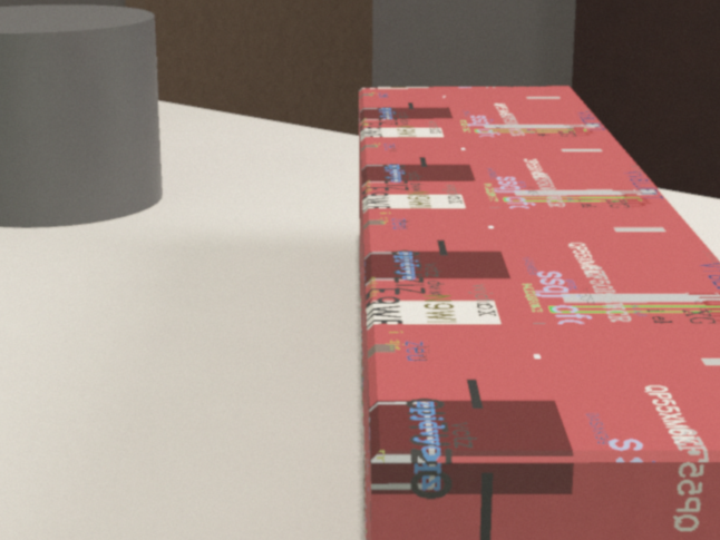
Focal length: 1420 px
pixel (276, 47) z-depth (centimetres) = 244.1
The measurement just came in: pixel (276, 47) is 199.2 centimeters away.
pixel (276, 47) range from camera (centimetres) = 199.2
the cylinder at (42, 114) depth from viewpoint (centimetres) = 27
